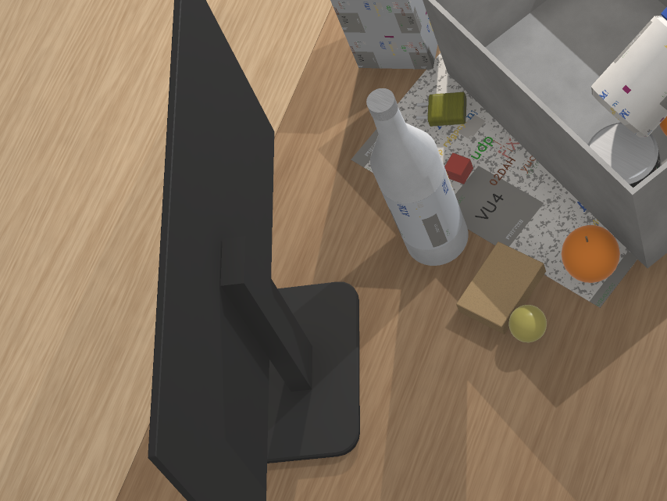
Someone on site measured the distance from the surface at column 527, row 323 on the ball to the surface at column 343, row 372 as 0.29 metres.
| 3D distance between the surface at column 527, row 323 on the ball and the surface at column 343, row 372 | 0.29 metres |
